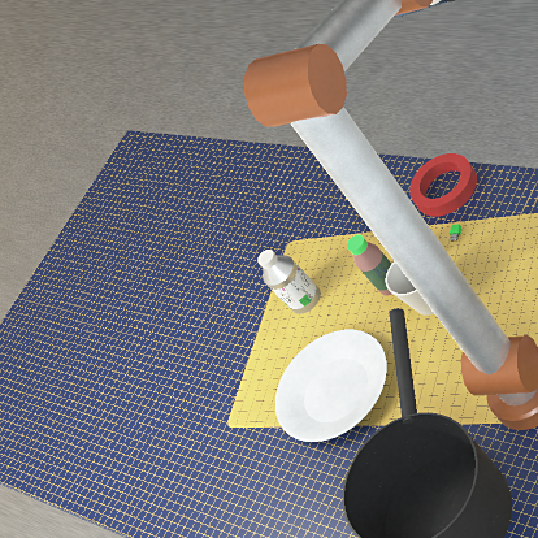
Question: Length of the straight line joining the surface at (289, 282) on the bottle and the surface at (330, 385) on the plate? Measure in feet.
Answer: ~0.6 feet

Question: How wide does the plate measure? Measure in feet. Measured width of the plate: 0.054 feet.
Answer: I think there's been a mix-up: it looks like 0.7 feet, not 0.054 feet.

